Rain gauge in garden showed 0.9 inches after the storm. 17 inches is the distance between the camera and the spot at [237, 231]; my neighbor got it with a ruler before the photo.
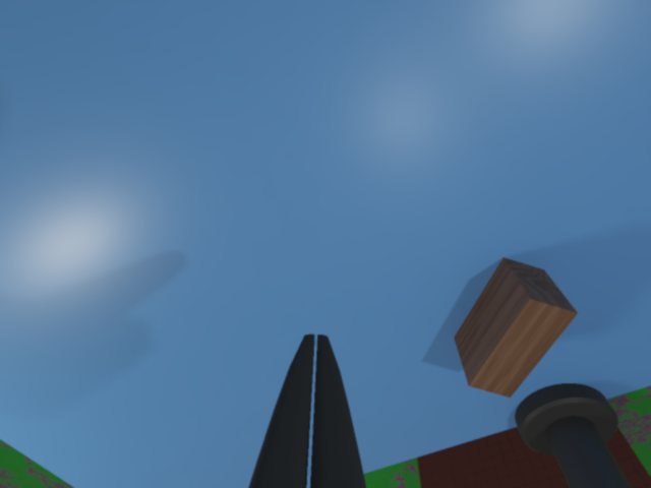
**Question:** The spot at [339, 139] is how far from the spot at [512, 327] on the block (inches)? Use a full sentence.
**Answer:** The 3D distance between the spot at [512, 327] on the block and the spot at [339, 139] comes to 9.8 inches.

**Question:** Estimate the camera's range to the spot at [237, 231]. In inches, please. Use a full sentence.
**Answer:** The camera is separated from the spot at [237, 231] by 17 inches.

